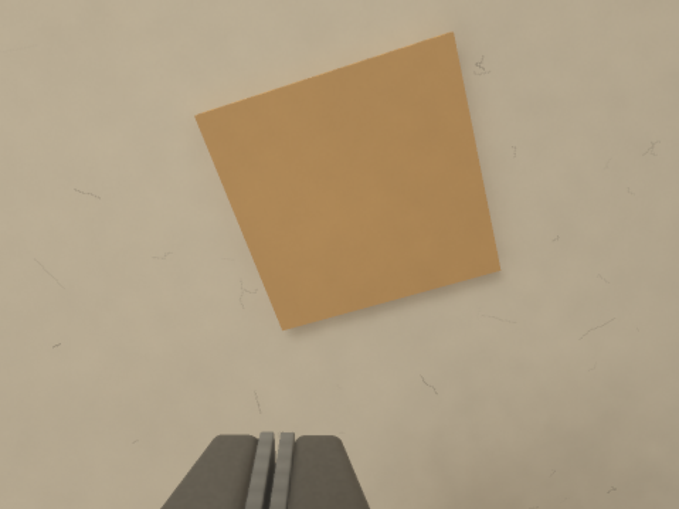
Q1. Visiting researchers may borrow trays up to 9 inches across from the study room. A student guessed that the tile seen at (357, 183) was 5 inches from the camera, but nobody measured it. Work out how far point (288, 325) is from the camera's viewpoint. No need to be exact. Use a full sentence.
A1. The distance between the lens and point (288, 325) is 6 inches.

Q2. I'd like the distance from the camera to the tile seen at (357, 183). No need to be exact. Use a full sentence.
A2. Seen from the camera, the tile seen at (357, 183) lies at a depth of 6 inches.

